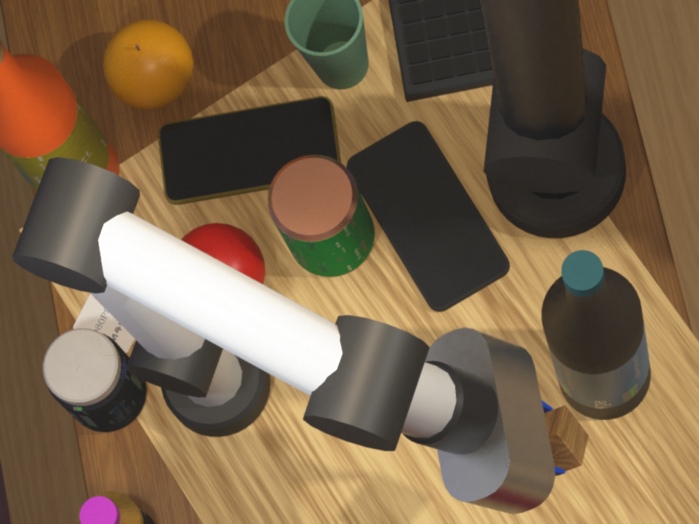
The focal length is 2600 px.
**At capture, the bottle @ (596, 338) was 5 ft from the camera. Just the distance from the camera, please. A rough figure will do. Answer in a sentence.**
The scene depth at the bottle @ (596, 338) is 5 ft.

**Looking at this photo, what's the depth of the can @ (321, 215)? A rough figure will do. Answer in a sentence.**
In camera coordinates, the can @ (321, 215) has a depth of 5 ft.

